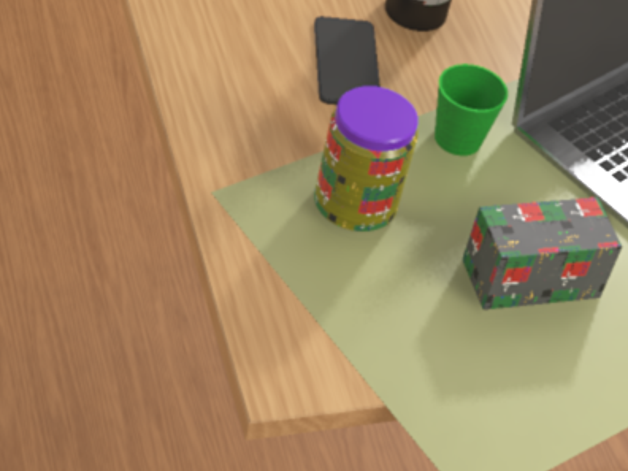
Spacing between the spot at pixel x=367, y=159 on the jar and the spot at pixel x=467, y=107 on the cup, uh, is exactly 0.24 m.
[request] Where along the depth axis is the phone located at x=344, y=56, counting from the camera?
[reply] about 1.8 m
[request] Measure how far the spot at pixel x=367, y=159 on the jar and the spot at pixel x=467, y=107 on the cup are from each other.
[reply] 0.24 m
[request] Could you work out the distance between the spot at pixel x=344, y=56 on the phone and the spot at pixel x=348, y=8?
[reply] about 0.1 m
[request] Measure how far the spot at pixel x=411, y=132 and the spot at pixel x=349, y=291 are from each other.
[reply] about 0.17 m
